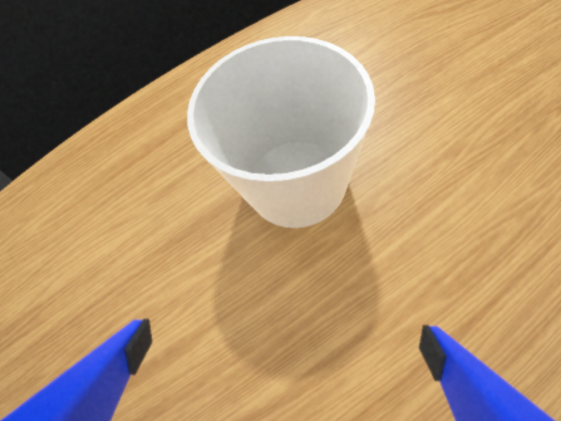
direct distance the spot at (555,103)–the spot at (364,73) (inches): 7.2
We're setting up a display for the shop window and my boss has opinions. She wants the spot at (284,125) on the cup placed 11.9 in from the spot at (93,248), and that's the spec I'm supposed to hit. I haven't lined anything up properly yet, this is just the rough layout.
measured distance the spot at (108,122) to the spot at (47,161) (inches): 2.4
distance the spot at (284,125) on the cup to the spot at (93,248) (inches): 5.9
